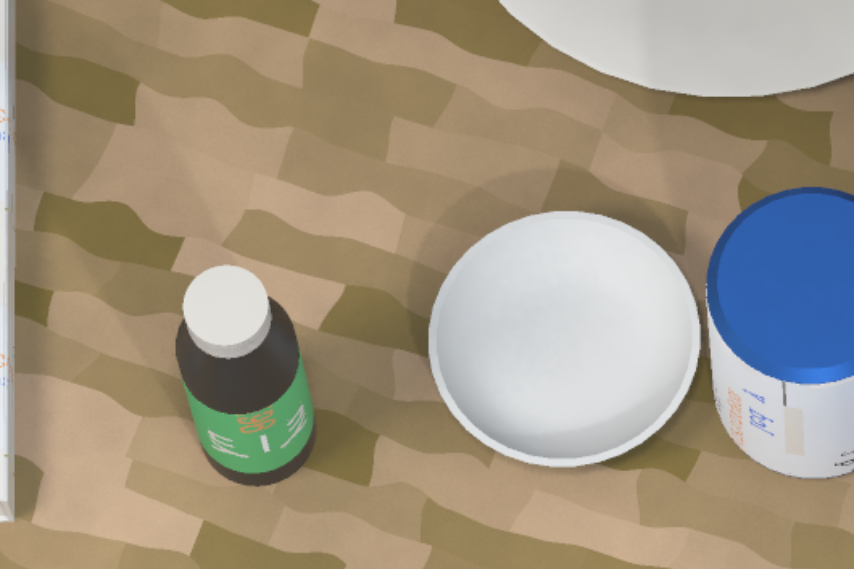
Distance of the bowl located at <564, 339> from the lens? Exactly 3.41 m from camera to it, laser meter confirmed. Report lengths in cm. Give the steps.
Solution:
Distance = 341.0 cm, as given
Answer: 341.0 cm
